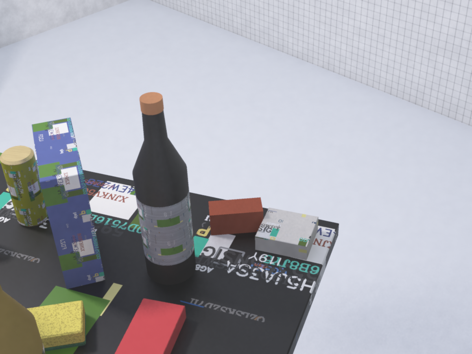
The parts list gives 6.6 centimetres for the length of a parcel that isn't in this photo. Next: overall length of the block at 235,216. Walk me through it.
Distance ≈ 109.5 cm
Edges: (209, 218), (262, 214)
Size in the image = √((262 − 209)² + (218 − 214)²) = 53 px
Focal length ≈ 680 px
Actual size = distance × size in the image / focal length = 109.5 × 53 / 680 = 8.5 cm
